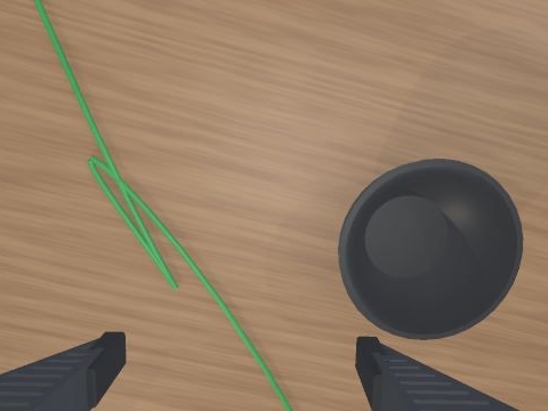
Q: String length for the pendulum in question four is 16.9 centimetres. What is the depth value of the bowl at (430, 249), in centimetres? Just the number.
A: 22.2
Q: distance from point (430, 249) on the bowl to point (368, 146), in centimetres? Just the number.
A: 7
